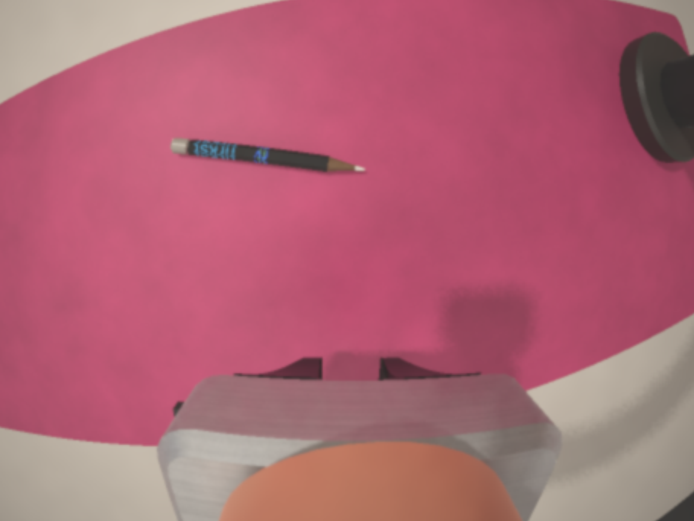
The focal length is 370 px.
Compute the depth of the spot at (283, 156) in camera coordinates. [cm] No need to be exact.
roughly 16 cm
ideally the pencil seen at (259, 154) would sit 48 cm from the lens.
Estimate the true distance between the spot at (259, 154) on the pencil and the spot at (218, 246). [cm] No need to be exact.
roughly 5 cm
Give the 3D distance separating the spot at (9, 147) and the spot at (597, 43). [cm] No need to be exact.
roughly 38 cm
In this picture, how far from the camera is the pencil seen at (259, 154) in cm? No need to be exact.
roughly 16 cm
